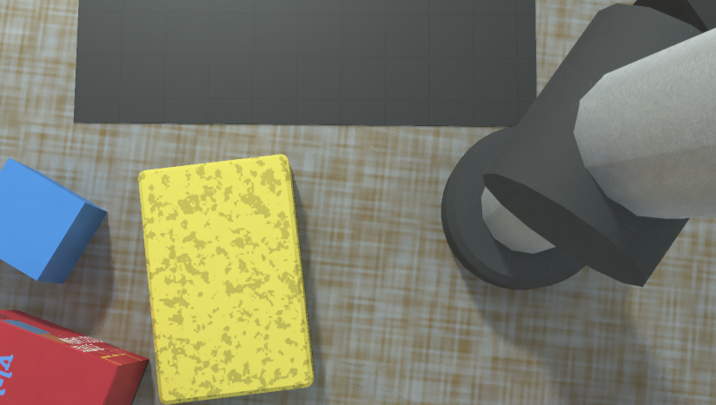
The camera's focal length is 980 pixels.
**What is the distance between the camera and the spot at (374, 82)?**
51.5 cm.

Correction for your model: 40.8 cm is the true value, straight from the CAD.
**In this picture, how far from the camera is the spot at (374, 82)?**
40.8 cm.

